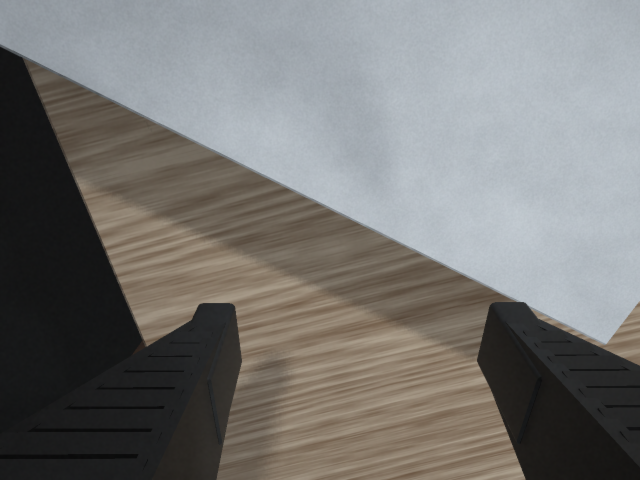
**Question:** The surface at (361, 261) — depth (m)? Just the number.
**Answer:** 0.19

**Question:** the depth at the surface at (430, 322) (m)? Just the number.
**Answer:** 0.202

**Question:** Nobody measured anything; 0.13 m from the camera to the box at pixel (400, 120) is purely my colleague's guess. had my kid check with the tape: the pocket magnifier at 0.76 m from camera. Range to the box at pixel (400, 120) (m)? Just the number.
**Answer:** 0.126

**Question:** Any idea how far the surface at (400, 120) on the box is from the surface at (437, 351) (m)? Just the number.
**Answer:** 0.131

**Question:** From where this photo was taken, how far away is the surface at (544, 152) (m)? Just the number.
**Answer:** 0.131

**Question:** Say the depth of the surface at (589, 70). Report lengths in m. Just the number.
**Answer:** 0.125

